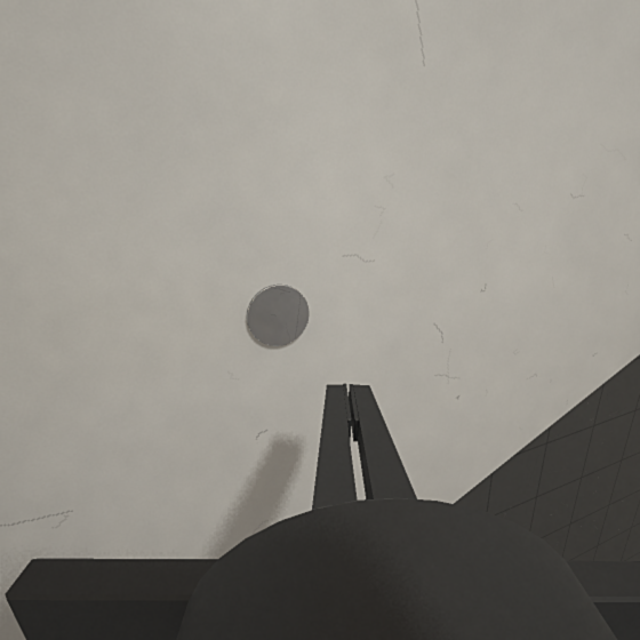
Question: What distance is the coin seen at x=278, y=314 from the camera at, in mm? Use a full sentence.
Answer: In camera coordinates, the coin seen at x=278, y=314 has a depth of 137 millimeters.

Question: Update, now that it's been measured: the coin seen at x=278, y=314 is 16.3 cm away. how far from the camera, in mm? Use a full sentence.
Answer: The coin seen at x=278, y=314 is at a depth of 163 millimeters.

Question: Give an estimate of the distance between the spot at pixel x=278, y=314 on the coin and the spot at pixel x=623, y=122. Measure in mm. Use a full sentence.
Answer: Measured in 3D, the distance from the spot at pixel x=278, y=314 on the coin to the spot at pixel x=623, y=122 is 237 millimeters.

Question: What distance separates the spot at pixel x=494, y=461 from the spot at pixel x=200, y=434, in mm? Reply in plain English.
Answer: Straight-line distance, the spot at pixel x=494, y=461 to the spot at pixel x=200, y=434: 214 millimeters.

